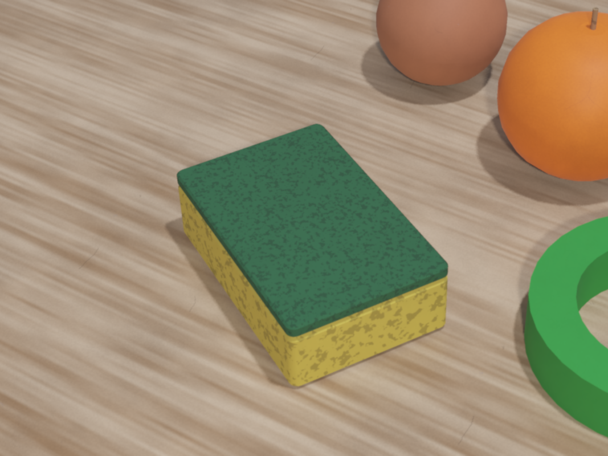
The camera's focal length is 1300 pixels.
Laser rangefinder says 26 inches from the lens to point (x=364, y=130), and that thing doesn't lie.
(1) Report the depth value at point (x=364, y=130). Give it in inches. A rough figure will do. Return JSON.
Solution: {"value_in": 26}
